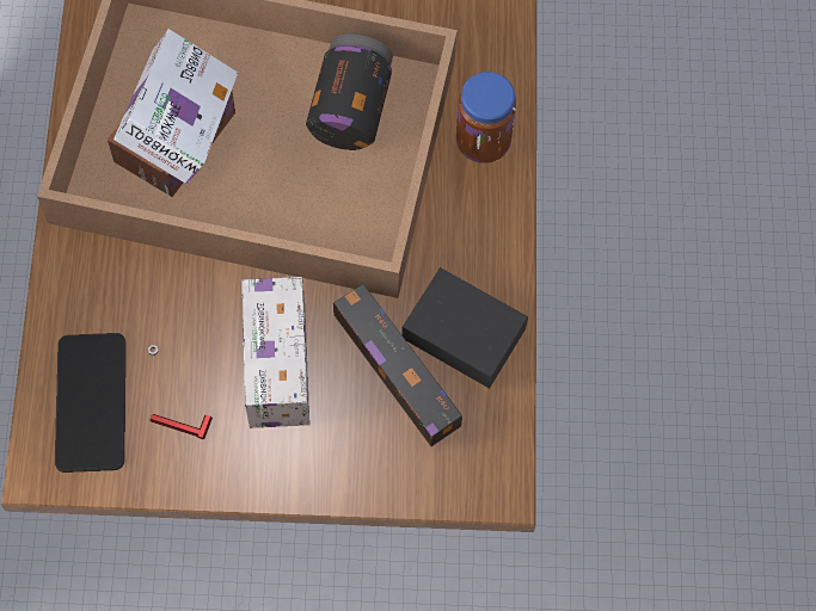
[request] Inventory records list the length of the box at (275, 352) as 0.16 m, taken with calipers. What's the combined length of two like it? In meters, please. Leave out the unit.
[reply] 0.32
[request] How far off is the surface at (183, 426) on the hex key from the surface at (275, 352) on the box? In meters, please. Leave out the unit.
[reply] 0.14
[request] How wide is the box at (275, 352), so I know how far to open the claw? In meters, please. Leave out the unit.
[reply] 0.07
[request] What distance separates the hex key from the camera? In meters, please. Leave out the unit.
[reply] 2.06
